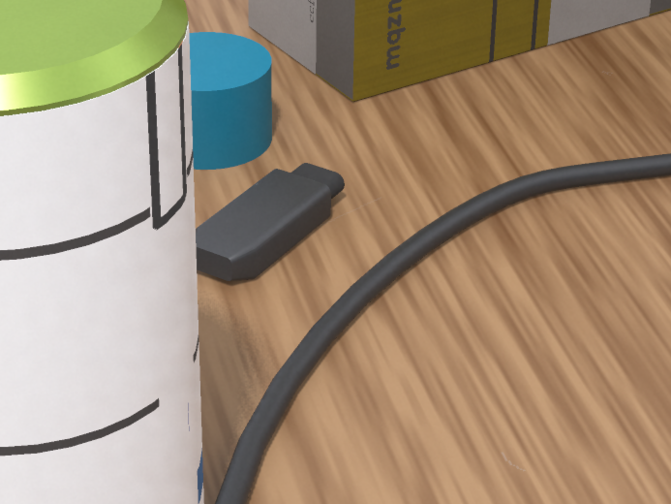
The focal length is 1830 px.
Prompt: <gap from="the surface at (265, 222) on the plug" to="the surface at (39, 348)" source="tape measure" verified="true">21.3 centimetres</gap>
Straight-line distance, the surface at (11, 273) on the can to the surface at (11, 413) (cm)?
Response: 3.7

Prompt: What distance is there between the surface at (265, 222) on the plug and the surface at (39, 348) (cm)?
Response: 21.3

